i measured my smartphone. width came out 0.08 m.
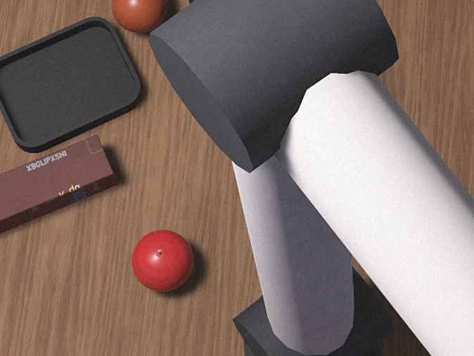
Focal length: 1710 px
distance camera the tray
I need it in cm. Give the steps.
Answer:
Real size ≈ 14.0 cm
Edges: (1, 113), (127, 55)
Size in pixels = sqrt((127 - 1)^2 + (113 - 55)^2) = 139 px
Distance from the camera = focal length * real size / size in pixels = 1710 * 14.0 / 139 = 172.2 cm
